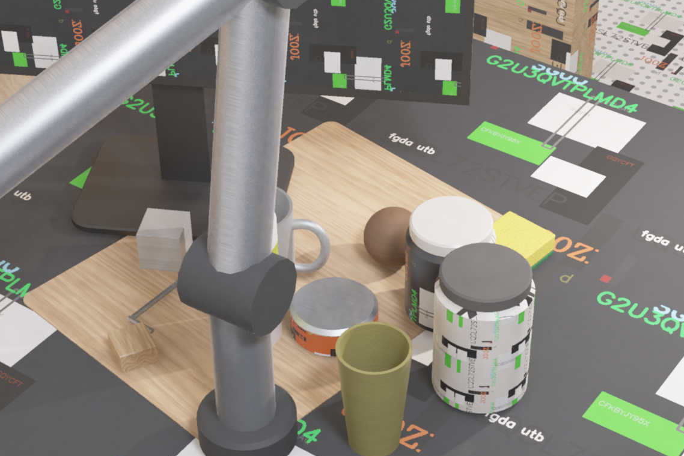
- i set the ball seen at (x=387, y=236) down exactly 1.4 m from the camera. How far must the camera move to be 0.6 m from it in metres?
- 0.8 m
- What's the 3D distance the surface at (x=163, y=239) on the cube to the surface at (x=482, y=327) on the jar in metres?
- 0.34 m
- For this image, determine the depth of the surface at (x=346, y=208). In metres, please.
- 1.51 m
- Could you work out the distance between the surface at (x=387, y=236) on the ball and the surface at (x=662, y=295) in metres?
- 0.25 m
